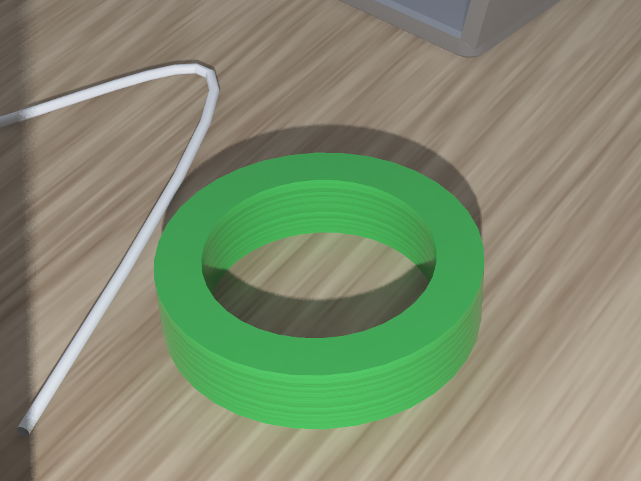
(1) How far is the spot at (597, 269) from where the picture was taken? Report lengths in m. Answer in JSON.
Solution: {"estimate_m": 0.463}
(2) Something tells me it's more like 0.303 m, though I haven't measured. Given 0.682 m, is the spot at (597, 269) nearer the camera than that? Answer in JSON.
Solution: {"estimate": true}
